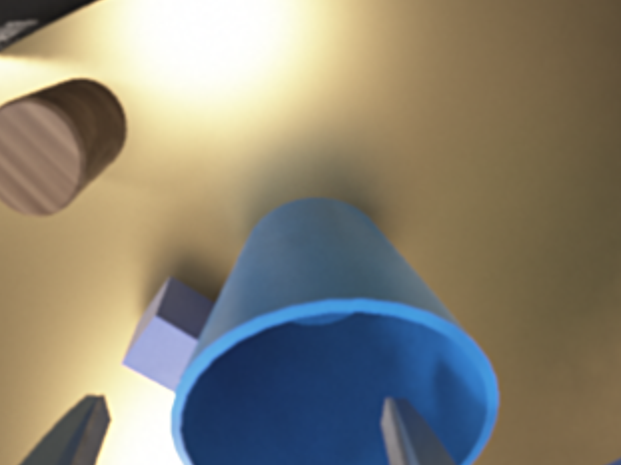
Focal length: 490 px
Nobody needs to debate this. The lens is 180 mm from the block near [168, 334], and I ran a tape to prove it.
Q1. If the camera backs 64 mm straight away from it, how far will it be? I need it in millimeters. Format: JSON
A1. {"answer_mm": 244}

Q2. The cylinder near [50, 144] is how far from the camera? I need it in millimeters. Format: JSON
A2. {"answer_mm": 131}

